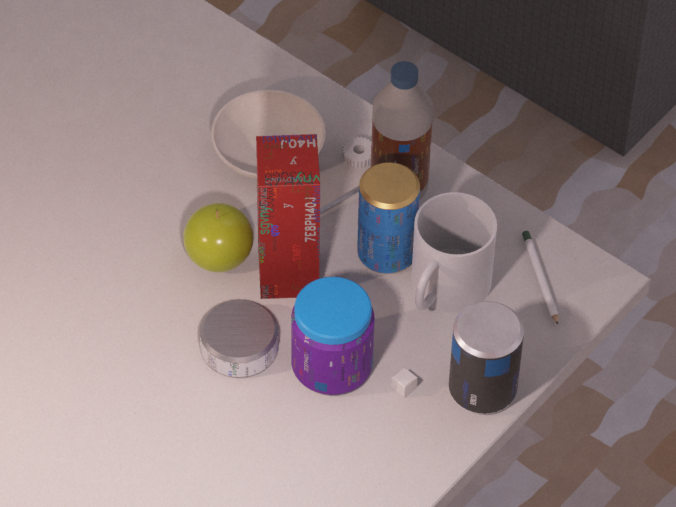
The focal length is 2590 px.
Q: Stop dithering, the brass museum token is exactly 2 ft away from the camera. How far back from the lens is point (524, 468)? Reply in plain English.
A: Point (524, 468) has a depth from the camera of 12 ft.
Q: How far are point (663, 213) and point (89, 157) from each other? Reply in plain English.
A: As the crow flies, point (663, 213) to point (89, 157) is 4 ft.
